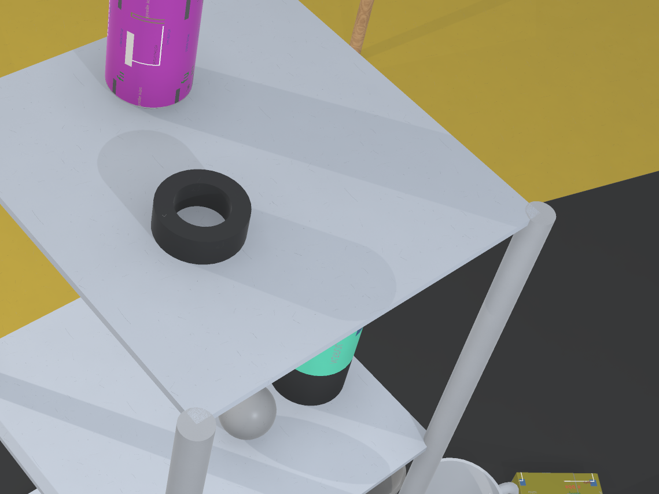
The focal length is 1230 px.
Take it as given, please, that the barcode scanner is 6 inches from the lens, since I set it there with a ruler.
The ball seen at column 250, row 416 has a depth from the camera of 34 inches.
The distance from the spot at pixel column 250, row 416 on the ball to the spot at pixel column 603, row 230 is 29 inches.
